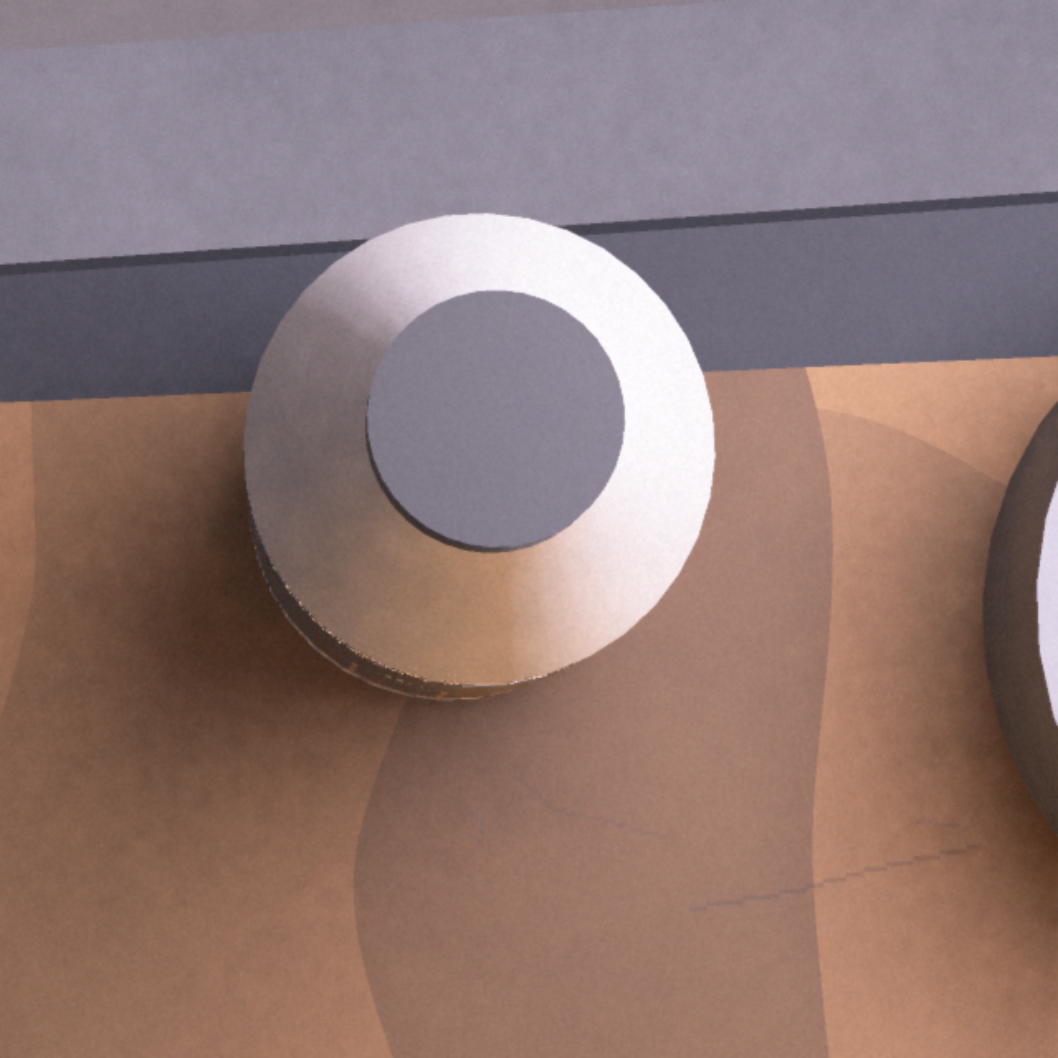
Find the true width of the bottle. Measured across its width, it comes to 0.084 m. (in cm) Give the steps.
True size = 8.4 cm (given)
Answer: 8.4 cm
